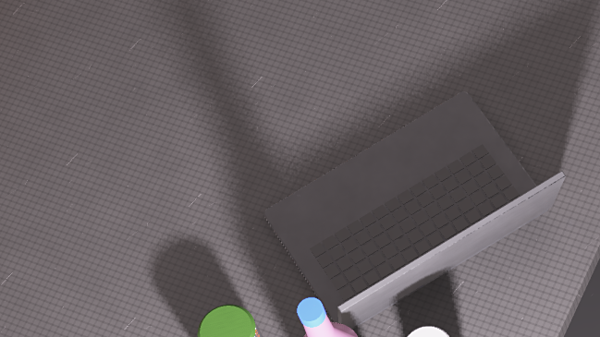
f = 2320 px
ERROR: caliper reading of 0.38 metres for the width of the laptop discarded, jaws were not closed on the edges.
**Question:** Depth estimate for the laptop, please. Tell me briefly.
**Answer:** 2.99 metres from the camera.

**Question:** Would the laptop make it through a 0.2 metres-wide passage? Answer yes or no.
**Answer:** no

